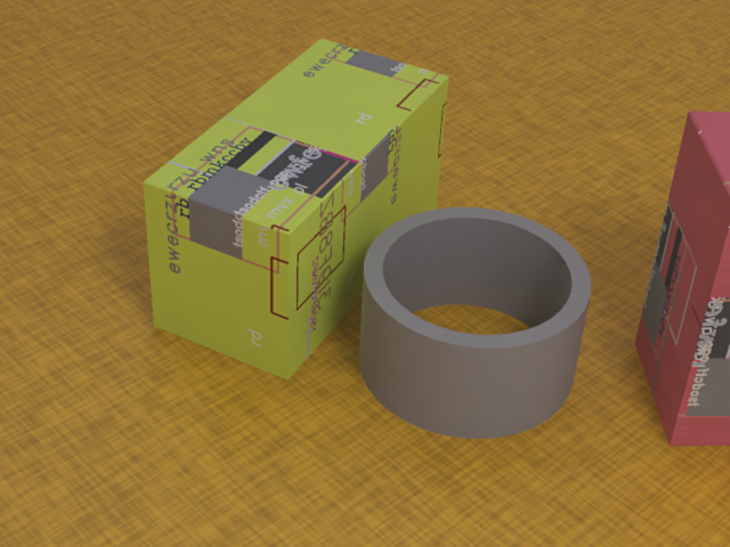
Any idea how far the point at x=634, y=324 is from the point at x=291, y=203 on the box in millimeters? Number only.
171
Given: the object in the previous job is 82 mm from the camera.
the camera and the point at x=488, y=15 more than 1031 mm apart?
no
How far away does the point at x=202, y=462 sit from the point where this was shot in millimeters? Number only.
492
